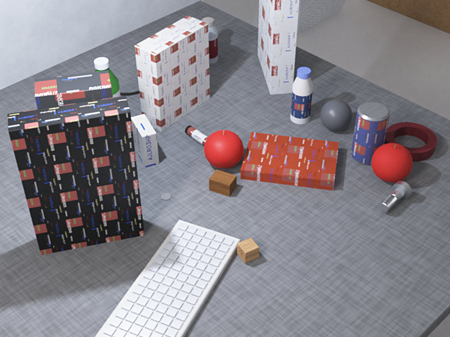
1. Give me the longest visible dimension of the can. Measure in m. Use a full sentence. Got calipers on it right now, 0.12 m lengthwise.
The span of the can along its longest direction is 0.12 m.
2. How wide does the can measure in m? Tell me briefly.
Width-wise, the can comes in at 0.06 m.
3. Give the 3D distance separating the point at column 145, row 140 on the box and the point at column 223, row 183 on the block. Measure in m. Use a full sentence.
Between the point at column 145, row 140 on the box and the point at column 223, row 183 on the block, the distance is 0.17 m.
